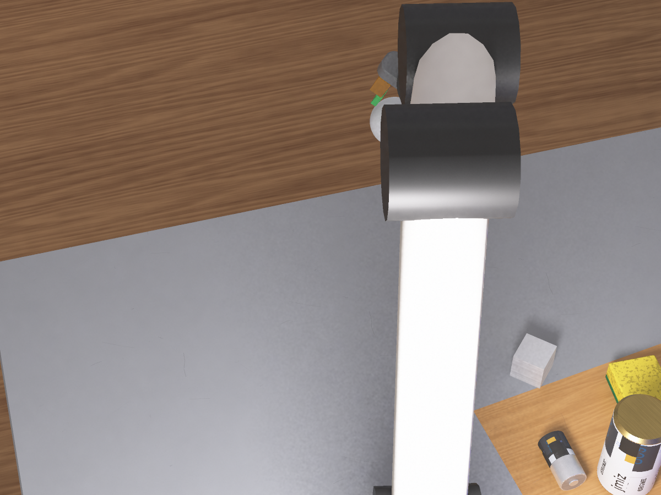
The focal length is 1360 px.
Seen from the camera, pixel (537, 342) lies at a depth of 164.4 cm.
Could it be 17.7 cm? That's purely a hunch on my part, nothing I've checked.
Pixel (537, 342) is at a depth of 164.4 cm.
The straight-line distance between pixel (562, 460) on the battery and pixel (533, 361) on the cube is 13.5 cm.
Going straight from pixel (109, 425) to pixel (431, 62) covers 68 cm.
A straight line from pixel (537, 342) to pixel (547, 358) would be 2.6 cm long.
